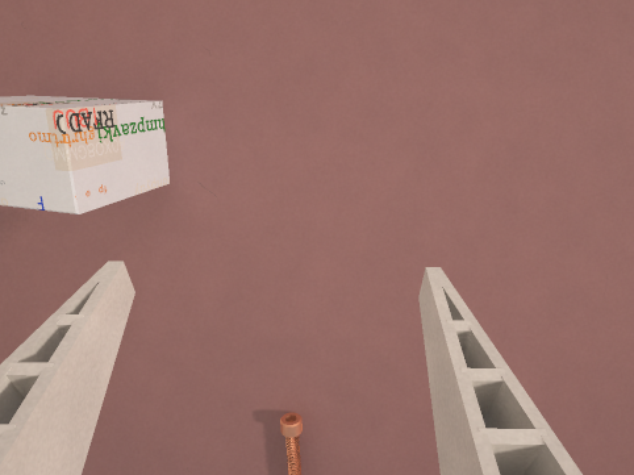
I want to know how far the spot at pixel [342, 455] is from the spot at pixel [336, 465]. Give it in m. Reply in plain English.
~0.009 metres
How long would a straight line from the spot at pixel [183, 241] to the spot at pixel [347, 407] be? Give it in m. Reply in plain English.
Close to 0.13 metres.
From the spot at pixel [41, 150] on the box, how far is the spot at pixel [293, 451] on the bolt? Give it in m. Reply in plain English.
It comes to 0.203 metres.
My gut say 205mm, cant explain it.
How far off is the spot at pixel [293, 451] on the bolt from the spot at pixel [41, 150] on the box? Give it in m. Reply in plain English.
Around 0.203 metres, point to point.
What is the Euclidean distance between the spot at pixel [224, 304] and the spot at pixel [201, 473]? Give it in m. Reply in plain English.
That's roughly 0.13 metres.
